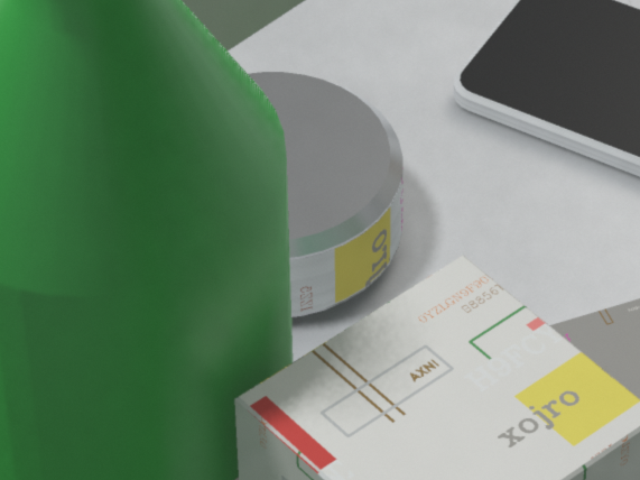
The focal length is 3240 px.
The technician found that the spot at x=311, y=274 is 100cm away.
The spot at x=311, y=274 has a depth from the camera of 100cm.
